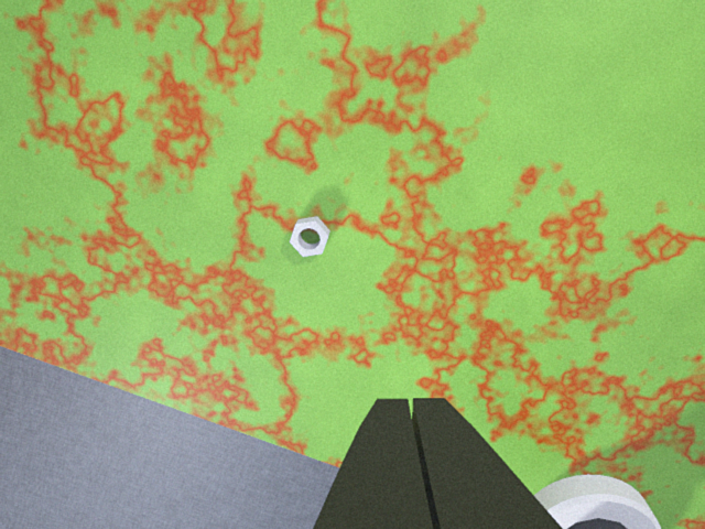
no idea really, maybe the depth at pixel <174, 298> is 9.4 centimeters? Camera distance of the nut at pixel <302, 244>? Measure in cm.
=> Roughly 29.3 centimeters from the viewpoint.
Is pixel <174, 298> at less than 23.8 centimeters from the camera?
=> no
